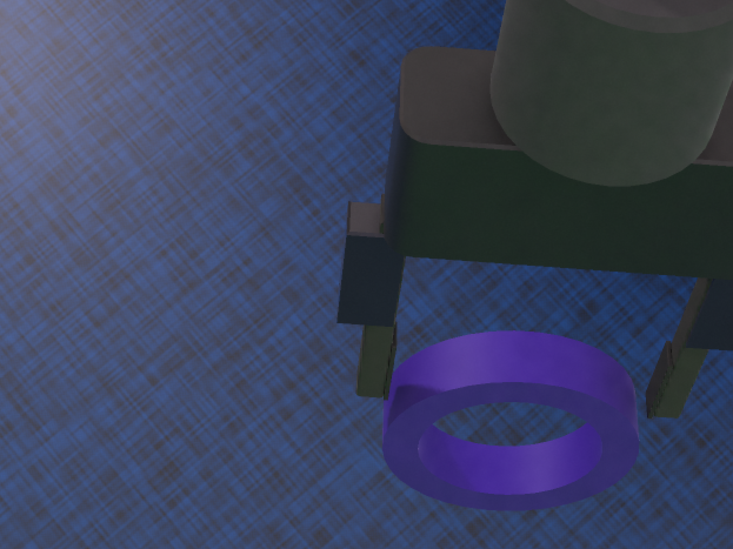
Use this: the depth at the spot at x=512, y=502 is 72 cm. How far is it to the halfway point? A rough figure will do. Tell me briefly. That would be 36 cm.
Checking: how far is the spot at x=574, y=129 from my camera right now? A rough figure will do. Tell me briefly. Depth: 49 cm.
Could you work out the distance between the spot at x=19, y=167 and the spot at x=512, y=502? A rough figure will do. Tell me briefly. Straight line: 95 cm.
